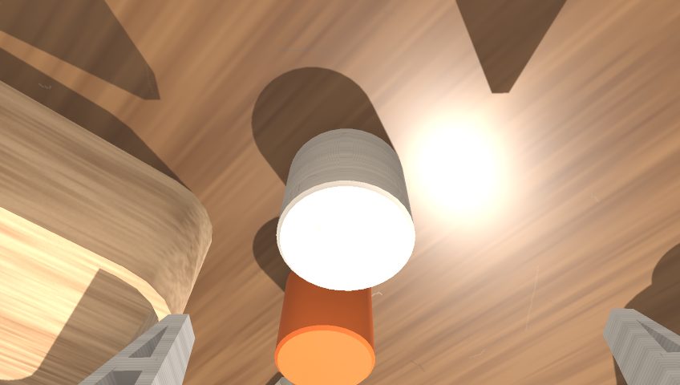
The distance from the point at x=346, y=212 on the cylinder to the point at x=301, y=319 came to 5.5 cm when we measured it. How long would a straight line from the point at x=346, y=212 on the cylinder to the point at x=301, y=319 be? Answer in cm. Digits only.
5.5
